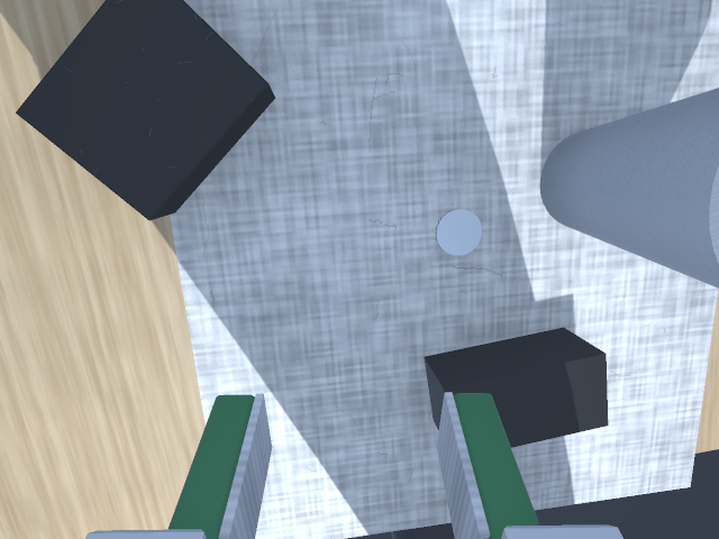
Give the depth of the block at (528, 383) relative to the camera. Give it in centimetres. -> approx. 20 centimetres
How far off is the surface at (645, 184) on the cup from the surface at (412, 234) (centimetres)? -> approx. 10 centimetres
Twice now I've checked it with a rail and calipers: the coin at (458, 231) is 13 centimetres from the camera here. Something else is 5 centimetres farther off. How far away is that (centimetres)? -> 18 centimetres
